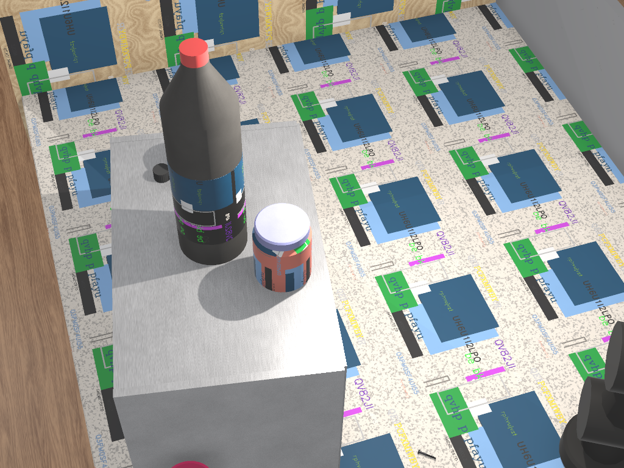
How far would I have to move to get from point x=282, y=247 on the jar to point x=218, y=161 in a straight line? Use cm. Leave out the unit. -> 12.6
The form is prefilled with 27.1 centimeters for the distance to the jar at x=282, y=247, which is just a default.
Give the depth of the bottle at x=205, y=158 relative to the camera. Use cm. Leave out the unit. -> 106.8
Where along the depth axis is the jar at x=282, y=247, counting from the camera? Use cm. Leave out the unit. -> 111.7
